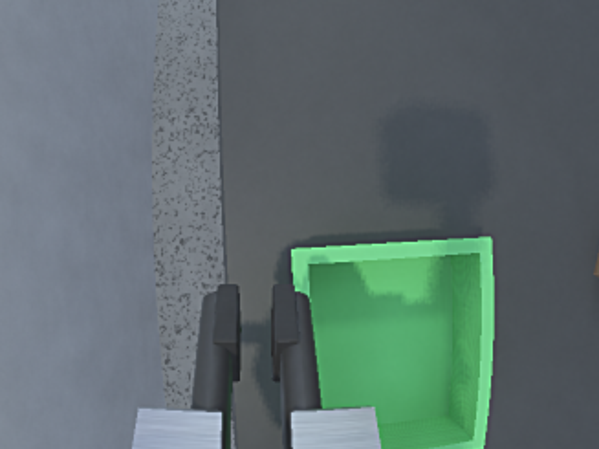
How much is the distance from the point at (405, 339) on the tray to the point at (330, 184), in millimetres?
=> About 85 millimeters.
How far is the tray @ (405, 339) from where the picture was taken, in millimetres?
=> About 178 millimeters.
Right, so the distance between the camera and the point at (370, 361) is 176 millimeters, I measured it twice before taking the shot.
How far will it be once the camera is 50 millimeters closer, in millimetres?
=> 126 millimeters.
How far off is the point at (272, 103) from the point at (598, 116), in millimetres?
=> About 212 millimeters.
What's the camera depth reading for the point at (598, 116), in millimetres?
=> About 194 millimeters.
